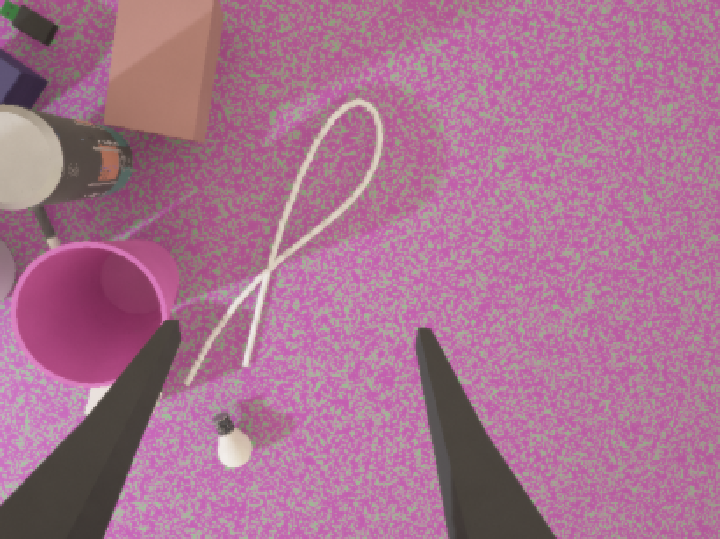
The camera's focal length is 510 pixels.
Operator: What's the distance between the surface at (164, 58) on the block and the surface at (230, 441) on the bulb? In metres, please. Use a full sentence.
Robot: Going straight from the surface at (164, 58) on the block to the surface at (230, 441) on the bulb covers 0.288 meters.
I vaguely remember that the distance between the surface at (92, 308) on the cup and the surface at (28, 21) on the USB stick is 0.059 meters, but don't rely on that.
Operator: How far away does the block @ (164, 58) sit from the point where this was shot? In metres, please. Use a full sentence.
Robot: The distance between the lens and the block @ (164, 58) is 0.315 meters.
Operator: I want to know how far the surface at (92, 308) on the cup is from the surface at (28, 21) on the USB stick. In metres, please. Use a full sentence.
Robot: Taking depth into account, the surface at (92, 308) on the cup and the surface at (28, 21) on the USB stick are 0.209 meters apart.
